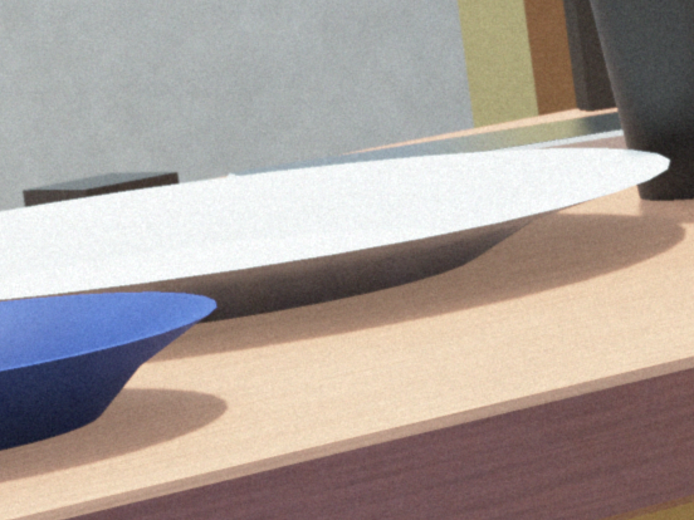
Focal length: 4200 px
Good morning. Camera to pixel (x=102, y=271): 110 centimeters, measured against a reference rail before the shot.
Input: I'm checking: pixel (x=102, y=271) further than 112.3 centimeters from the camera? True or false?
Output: false
